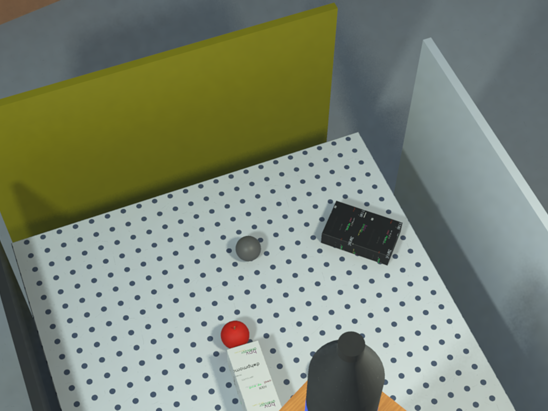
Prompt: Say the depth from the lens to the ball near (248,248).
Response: Roughly 216.4 centimeters.

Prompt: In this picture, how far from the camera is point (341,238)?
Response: Its depth is about 219.4 centimeters.

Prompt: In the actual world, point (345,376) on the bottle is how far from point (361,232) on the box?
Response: I get 112.5 centimeters.

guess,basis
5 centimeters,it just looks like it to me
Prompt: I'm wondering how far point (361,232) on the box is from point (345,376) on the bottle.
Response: ~112.5 centimeters

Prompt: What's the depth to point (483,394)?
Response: Approximately 203.7 centimeters.

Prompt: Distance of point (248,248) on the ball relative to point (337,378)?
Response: About 108 centimeters, straight-line.

